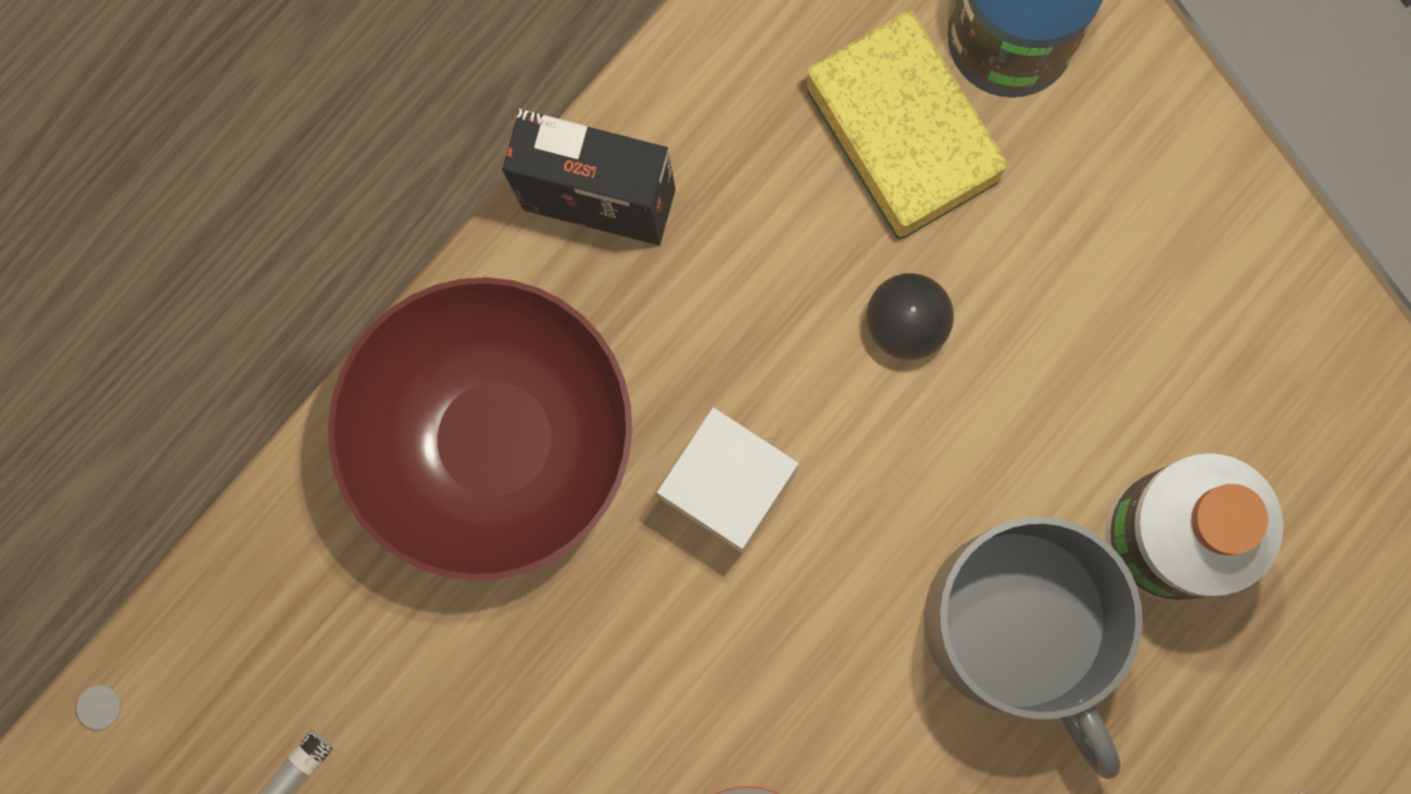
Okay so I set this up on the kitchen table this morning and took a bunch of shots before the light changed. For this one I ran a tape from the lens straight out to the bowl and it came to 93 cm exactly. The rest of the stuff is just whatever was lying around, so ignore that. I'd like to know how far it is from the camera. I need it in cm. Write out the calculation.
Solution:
Distance ≈ 93.0 cm (given)
So the depth is 93.0 cm.
